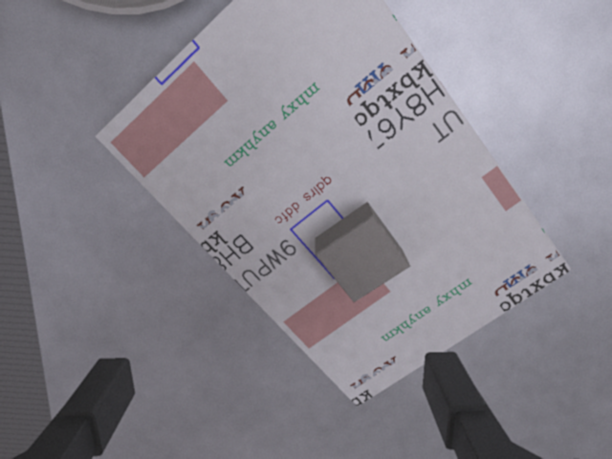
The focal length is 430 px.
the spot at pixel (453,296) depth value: 276 mm
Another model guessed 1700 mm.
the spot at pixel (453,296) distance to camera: 276 mm
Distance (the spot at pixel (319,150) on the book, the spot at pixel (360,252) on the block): 63 mm
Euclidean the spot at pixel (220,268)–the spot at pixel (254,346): 68 mm
